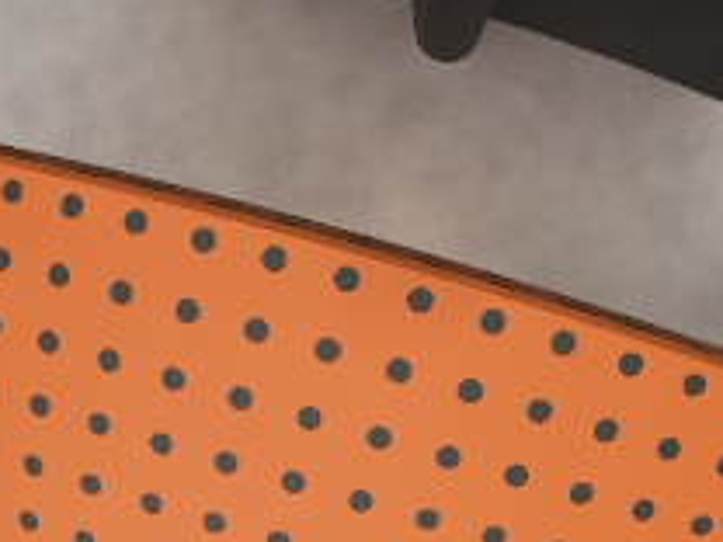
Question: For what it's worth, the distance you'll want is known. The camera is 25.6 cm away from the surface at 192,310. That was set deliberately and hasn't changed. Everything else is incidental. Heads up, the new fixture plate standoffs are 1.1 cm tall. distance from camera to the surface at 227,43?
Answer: approximately 148.1 cm

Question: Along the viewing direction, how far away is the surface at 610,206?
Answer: approximately 146.4 cm

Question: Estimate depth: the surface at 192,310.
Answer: 25.6 cm

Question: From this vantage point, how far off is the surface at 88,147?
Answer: approximately 153.1 cm

